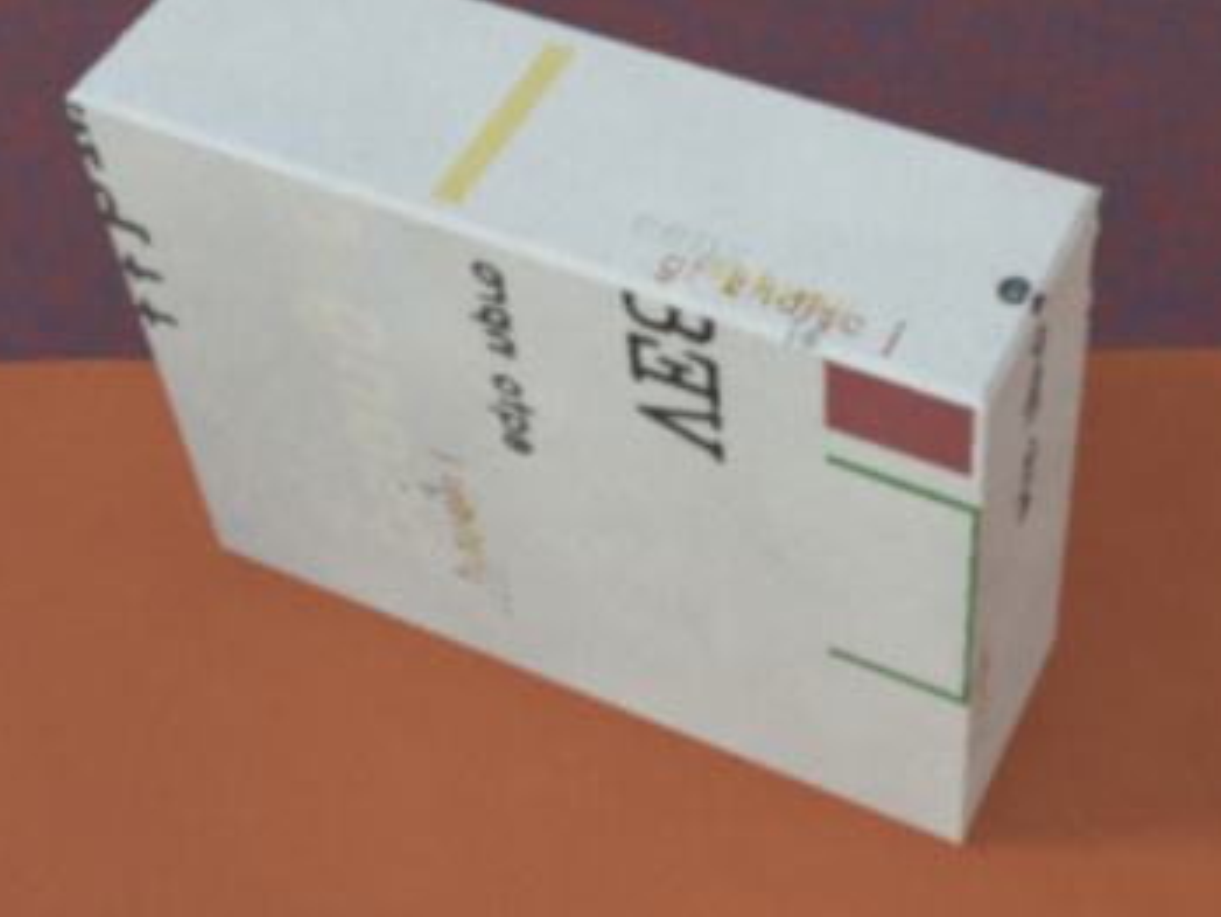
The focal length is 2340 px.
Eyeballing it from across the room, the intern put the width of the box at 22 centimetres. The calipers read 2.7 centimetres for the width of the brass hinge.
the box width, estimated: 9.2 centimetres
